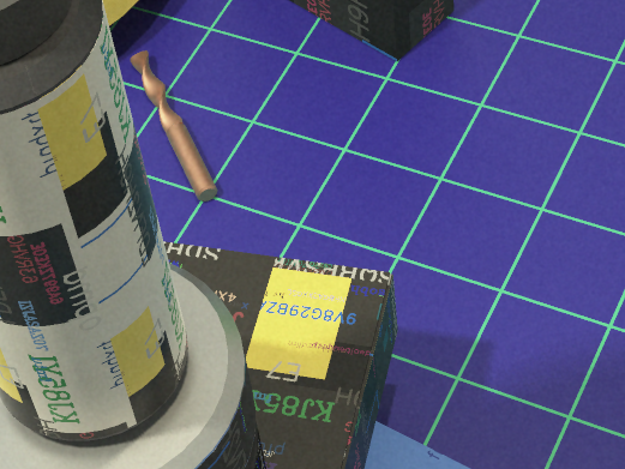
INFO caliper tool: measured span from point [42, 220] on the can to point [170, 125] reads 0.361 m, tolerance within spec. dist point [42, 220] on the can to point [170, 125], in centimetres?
36.1
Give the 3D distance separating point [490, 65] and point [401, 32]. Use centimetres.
4.4
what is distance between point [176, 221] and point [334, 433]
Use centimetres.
18.9
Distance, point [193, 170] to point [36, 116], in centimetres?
36.2
